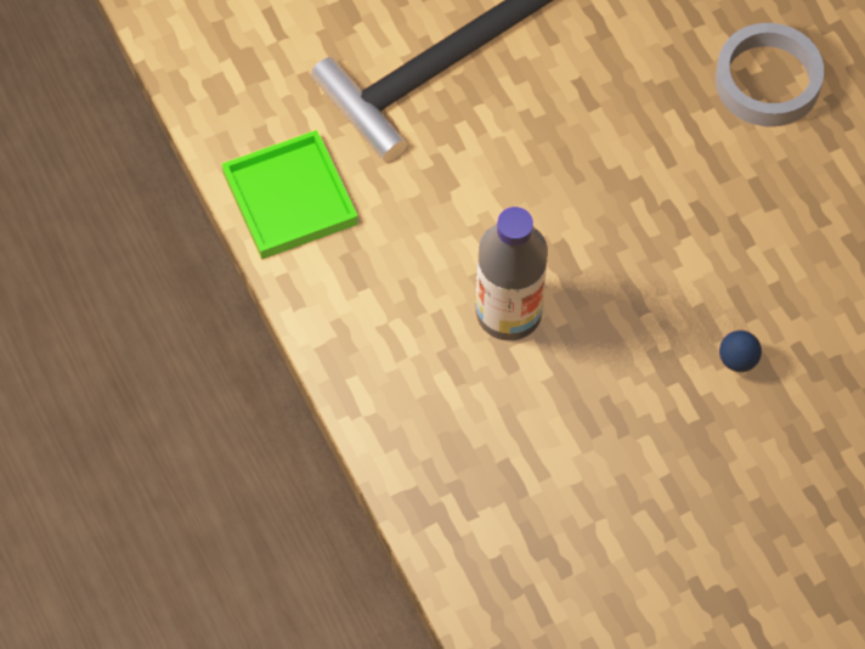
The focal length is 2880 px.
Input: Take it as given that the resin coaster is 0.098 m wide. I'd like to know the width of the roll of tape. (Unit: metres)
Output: 0.1 metres
